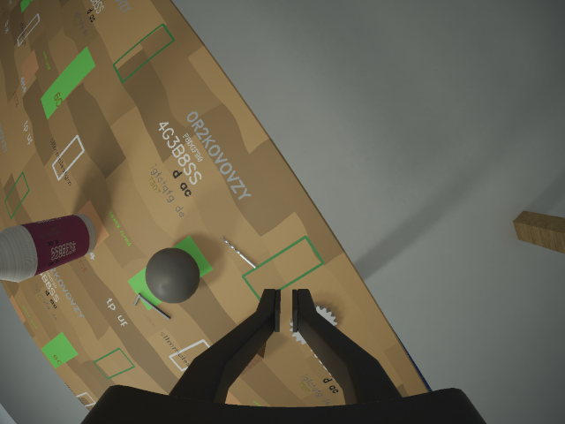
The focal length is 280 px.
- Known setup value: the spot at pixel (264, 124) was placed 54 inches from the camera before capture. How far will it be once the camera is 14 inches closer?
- 40 inches.
